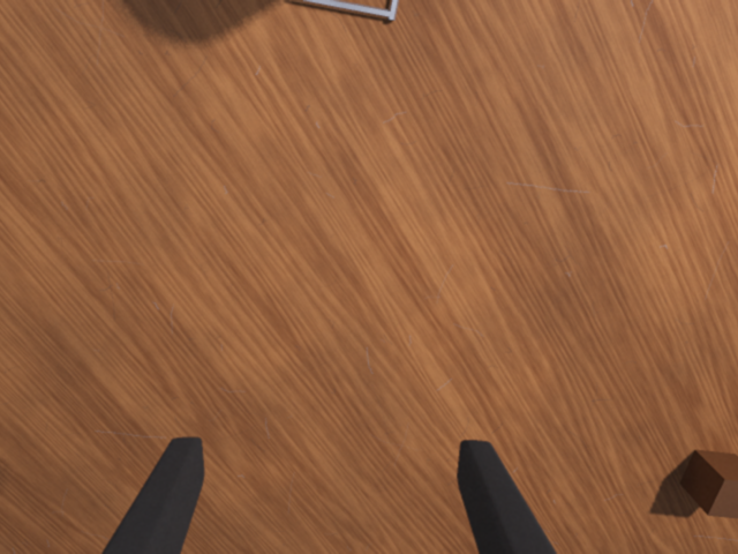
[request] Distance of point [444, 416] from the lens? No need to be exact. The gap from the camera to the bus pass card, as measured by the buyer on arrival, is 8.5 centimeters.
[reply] approximately 35 centimeters
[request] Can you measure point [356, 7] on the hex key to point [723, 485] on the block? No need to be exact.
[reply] approximately 35 centimeters
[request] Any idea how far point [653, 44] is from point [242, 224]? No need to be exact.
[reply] approximately 23 centimeters
